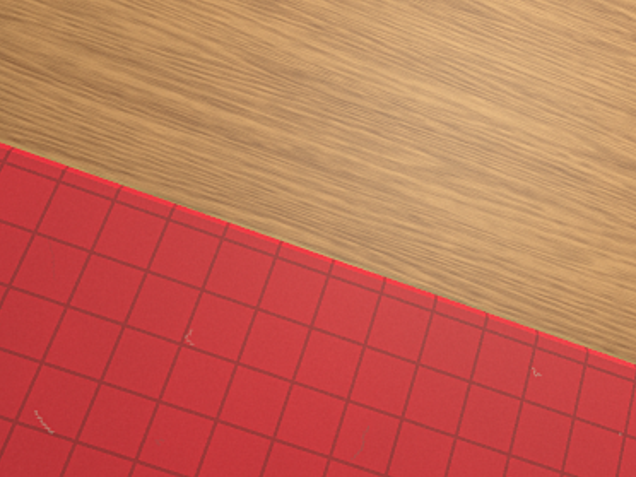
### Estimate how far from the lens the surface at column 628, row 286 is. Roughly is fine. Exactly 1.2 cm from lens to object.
It looks closer to 1.2 metres, so I'd double-check that 1.2 cm.

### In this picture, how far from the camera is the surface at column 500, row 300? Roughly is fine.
Looks like 1.17 metres.

